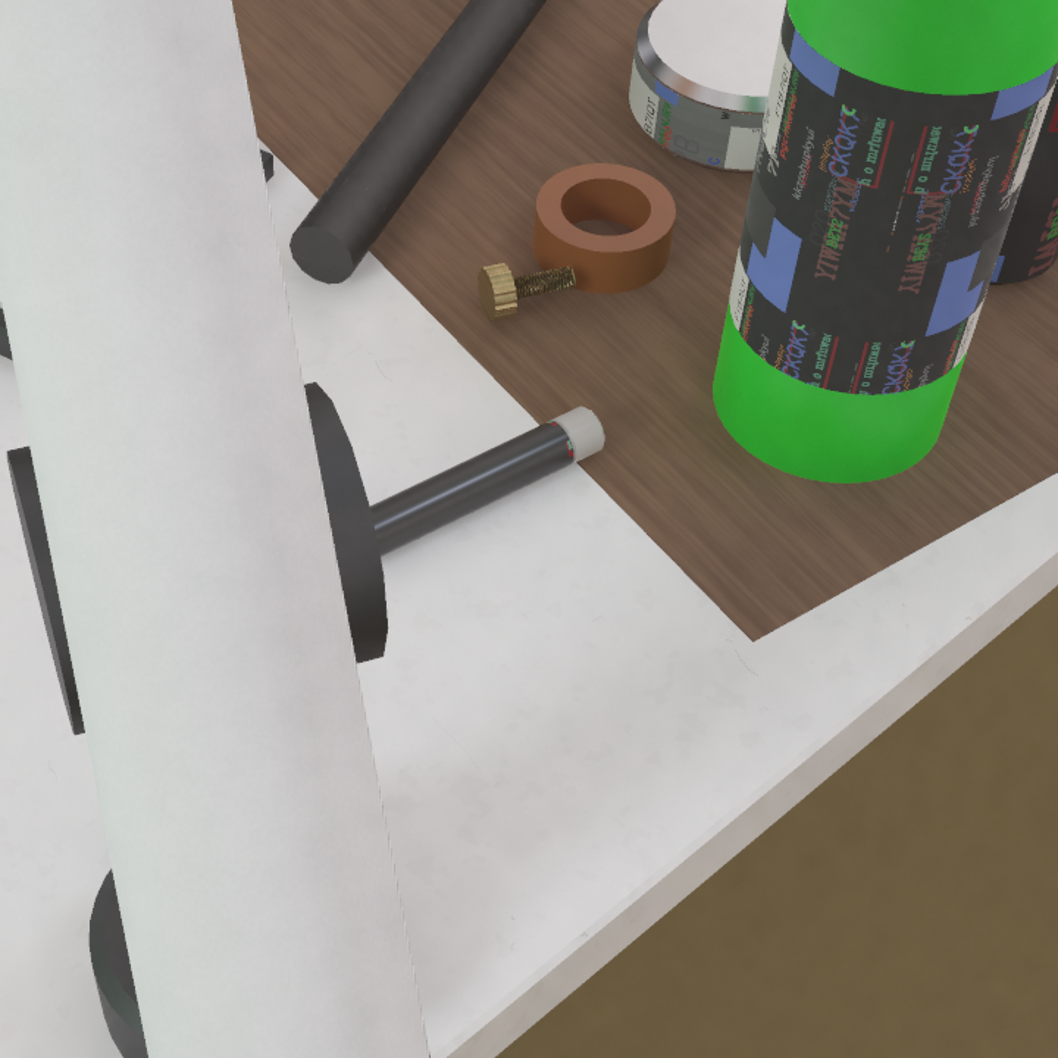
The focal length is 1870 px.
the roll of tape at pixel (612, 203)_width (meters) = 0.048
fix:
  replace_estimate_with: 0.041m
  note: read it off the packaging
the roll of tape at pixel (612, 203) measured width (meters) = 0.041
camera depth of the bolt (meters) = 0.549
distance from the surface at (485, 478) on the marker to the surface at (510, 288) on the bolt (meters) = 0.075
